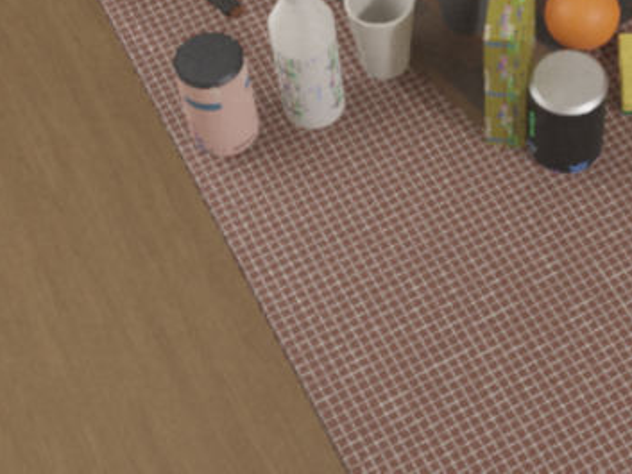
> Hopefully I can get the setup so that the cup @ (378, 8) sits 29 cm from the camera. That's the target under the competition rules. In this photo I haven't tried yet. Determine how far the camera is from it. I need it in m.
1.71 meters.
